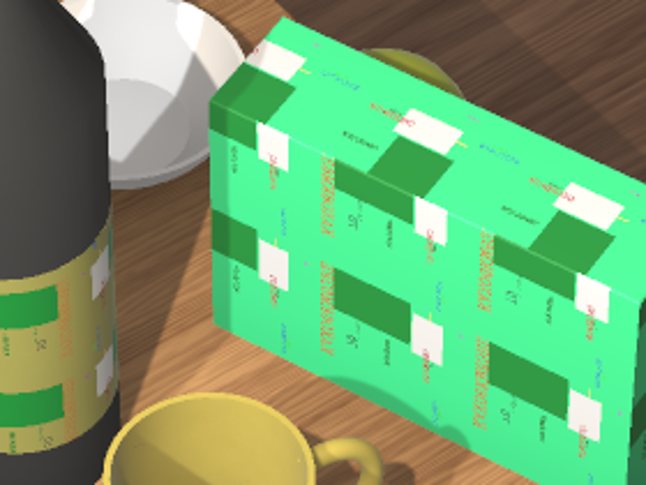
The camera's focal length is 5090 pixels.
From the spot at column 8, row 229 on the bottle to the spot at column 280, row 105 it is 0.16 m.
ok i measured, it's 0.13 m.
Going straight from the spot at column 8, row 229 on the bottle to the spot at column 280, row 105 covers 0.13 m.
